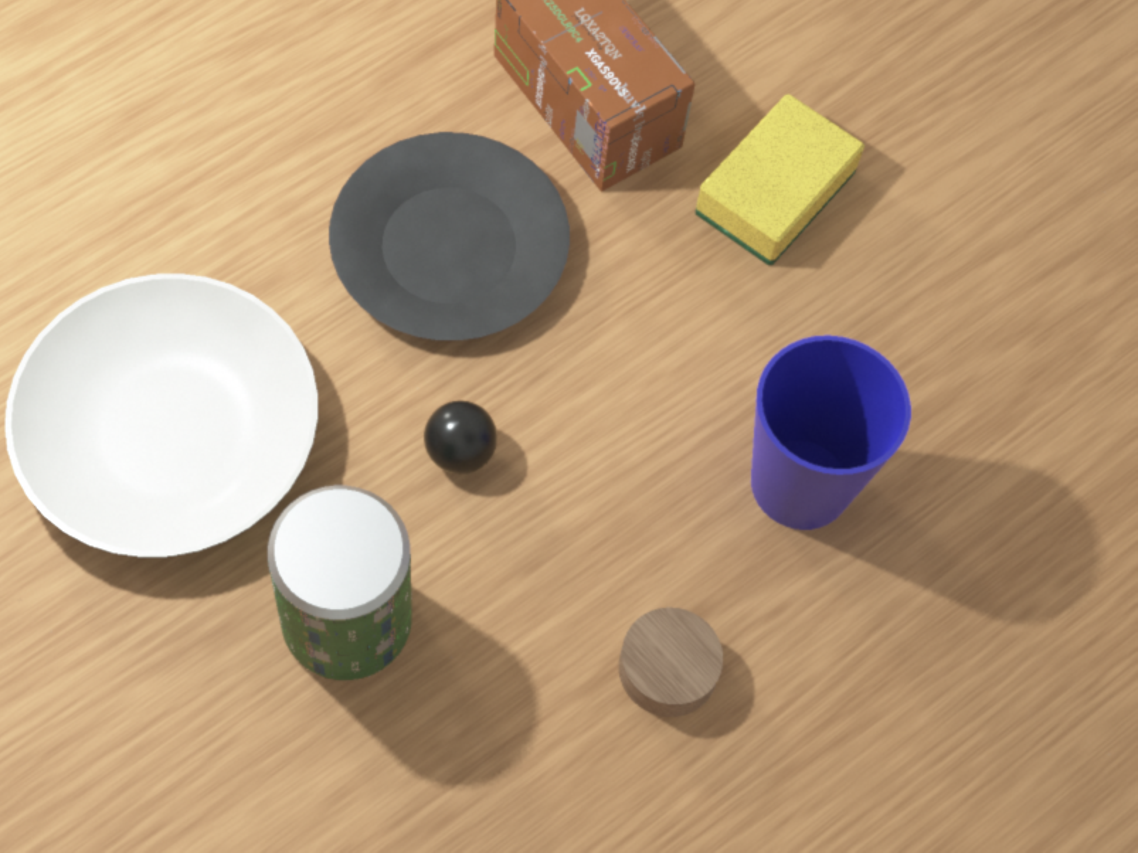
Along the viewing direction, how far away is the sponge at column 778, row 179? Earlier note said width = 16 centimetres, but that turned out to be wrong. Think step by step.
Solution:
Physical span: about 6.4 cm
Endpoints: (740, 144), (817, 213)
Apparent span = sqrt((817 - 740)^2 + (213 - 144)^2) = 103 px
Focal length: about 2000 px
Depth = focal length * physical span / apparent span = 2000 * 6.4 / 103 = 124.3 cm
